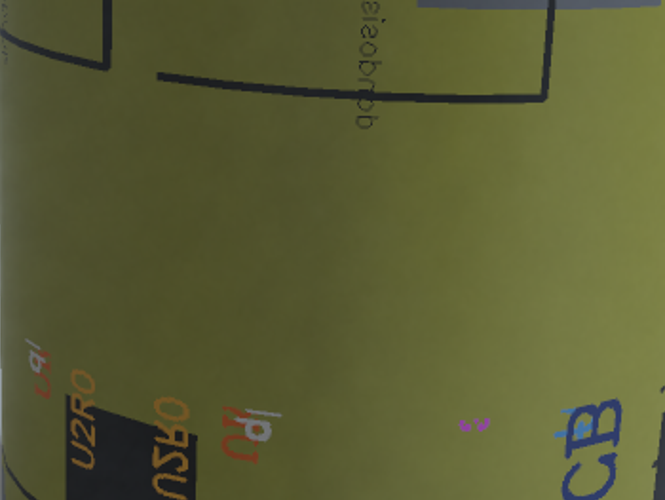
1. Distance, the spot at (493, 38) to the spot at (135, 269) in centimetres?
3.3 cm
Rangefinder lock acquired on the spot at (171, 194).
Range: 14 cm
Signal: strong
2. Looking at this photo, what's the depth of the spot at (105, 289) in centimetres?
14.6 cm
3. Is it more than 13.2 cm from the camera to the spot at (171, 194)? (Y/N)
Y
